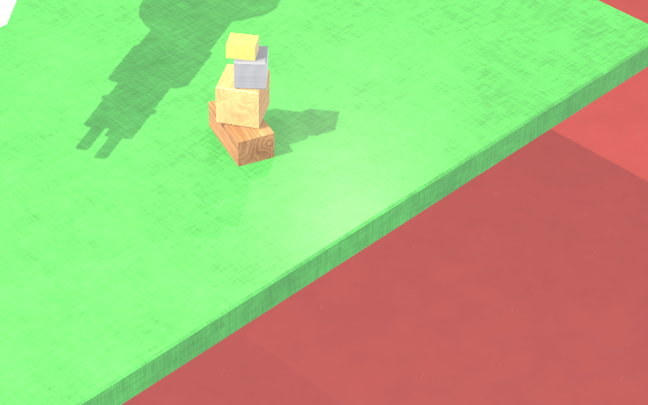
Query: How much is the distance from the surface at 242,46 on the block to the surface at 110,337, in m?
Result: 0.29m.
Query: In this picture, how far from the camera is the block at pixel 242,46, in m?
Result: 1.48m.
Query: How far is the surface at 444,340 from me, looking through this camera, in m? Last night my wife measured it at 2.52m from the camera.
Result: 2.52m.
